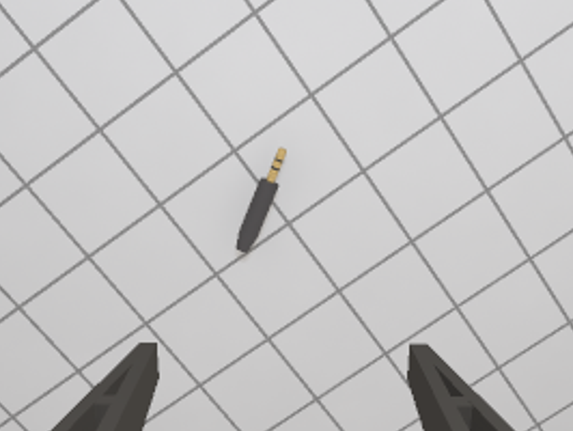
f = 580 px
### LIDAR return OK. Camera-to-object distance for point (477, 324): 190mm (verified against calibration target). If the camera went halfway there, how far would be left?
95mm.

